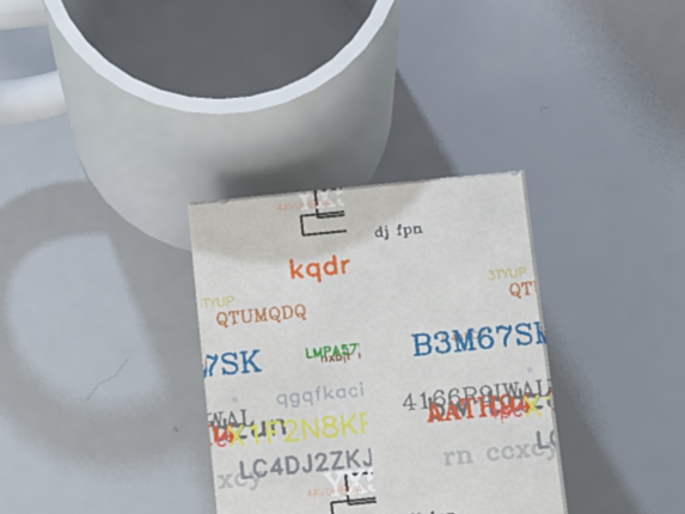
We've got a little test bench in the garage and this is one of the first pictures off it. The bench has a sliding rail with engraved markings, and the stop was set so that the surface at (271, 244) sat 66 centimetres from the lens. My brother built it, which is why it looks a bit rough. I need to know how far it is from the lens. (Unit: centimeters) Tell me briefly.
The surface at (271, 244) sits 66 centimeters from the camera.

